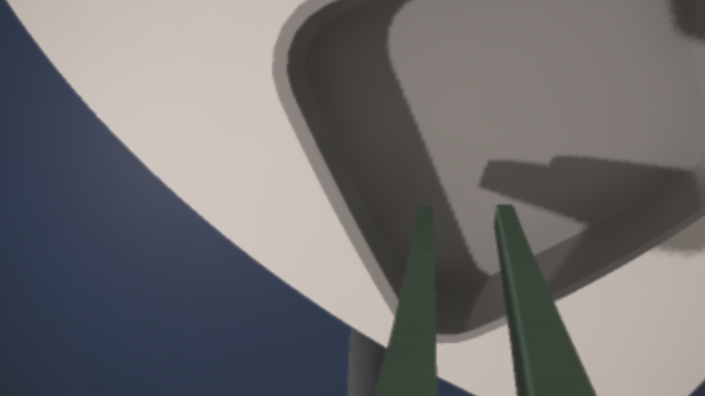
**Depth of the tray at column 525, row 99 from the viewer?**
122 mm.

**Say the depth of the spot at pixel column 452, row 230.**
141 mm.

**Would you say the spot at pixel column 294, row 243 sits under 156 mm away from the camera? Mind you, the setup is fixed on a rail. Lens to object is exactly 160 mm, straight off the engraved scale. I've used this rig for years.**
Nope.

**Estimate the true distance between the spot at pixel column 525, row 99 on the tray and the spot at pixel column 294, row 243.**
109 mm.

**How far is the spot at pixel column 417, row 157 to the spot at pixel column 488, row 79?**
40 mm.

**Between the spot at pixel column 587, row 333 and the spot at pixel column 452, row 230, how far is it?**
108 mm.

